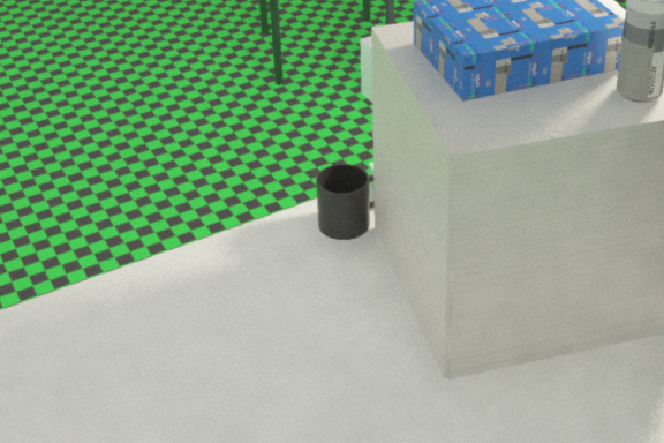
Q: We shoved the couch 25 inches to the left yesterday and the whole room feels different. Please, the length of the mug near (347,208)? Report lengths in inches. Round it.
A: ~4 inches.
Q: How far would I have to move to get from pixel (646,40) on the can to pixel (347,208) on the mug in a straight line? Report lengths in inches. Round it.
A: ~21 inches.
